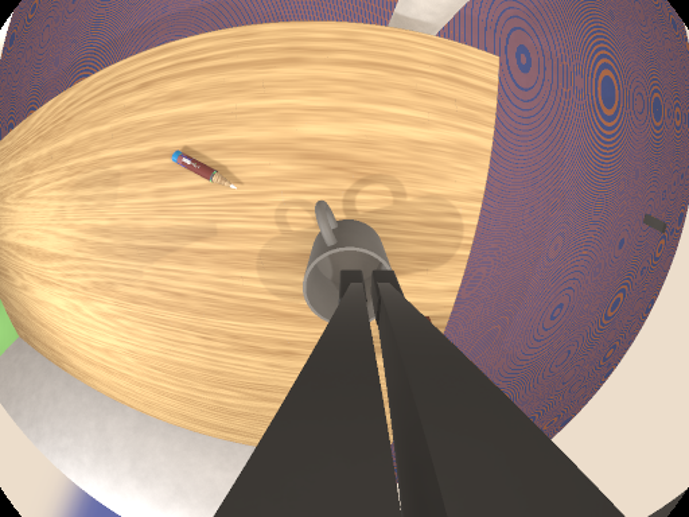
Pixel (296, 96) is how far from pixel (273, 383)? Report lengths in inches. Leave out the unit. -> 17.6
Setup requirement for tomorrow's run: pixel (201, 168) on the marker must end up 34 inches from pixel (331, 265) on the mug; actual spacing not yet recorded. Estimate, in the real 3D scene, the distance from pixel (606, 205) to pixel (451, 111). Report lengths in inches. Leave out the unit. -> 79.6
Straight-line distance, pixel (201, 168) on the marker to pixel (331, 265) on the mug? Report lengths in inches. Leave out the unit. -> 7.7
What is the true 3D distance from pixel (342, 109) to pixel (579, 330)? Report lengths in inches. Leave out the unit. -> 109.1
